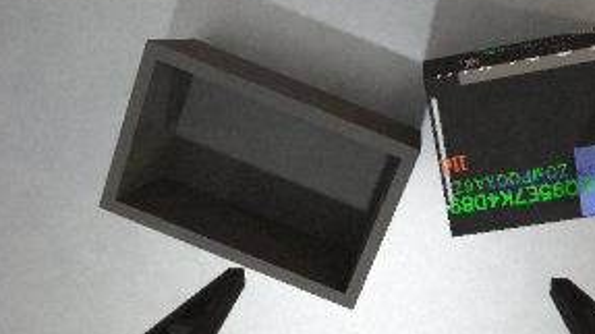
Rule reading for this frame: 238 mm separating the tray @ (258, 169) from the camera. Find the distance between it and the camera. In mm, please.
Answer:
From what you told me, 238 mm.
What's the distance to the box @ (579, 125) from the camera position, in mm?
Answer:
129 mm.
